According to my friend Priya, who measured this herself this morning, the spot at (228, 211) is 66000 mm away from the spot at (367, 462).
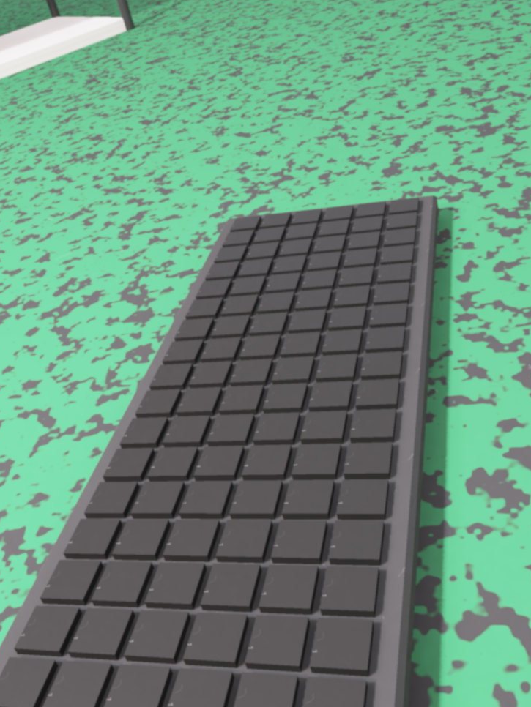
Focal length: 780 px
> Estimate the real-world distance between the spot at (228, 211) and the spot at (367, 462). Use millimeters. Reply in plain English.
I think there's been a mix-up: it looks like 297 mm, not 66000 mm.
